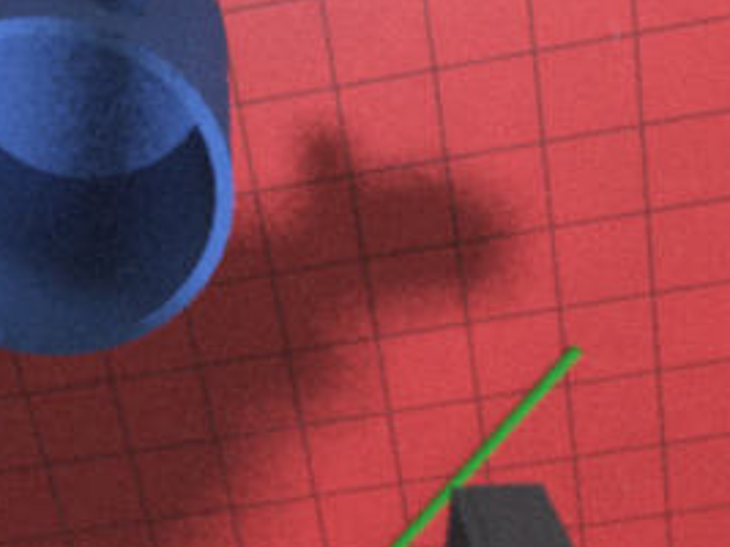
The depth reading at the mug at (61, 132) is 282 mm.
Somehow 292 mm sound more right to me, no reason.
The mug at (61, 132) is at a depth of 282 mm.
